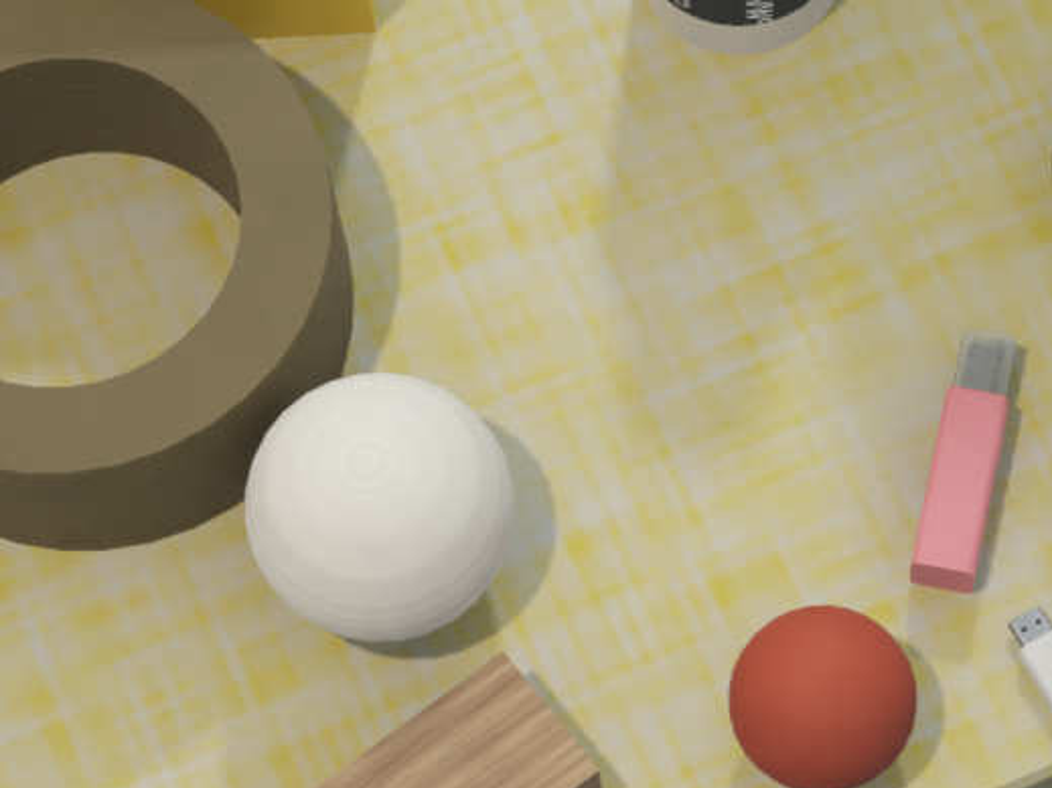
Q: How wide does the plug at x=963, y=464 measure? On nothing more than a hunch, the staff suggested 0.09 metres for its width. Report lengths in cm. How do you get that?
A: Distance from the camera ≈ 95.3 cm
Edge pixels: (935, 452), (996, 465)
Span in pixels = √((996 - 935)² + (465 - 452)²) = 62 px
Focal length ≈ 4420 px
Real span = distance from the camera × span in pixels / focal length = 95.3 × 62 / 4420 = 1.3 cm
